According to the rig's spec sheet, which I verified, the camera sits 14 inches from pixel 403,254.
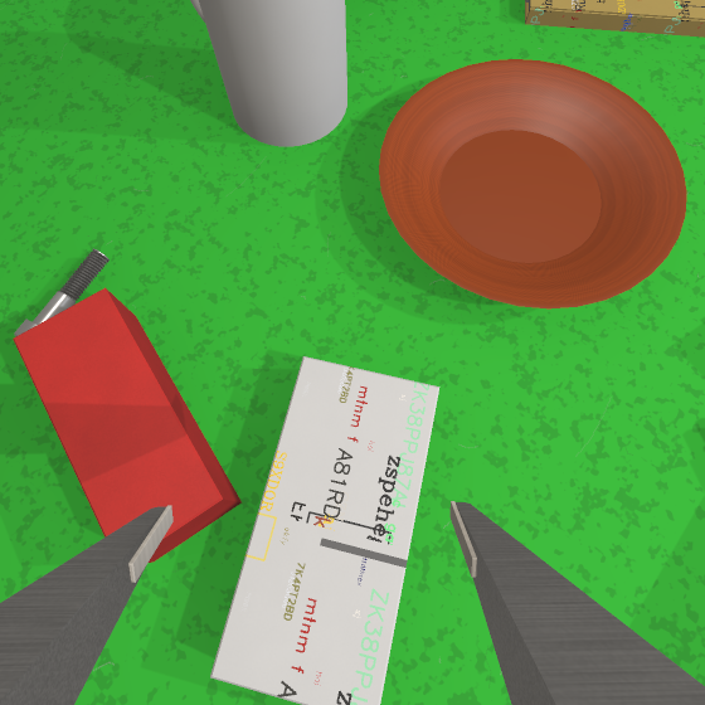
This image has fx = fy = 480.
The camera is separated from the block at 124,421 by 11 inches.
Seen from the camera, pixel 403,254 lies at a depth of 14 inches.
